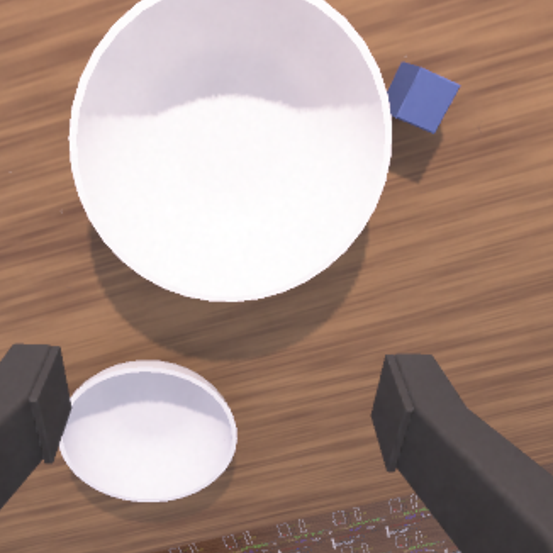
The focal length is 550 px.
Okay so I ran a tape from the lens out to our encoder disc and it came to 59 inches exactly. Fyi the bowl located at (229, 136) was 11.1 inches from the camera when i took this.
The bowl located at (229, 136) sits 11.1 inches from the camera.
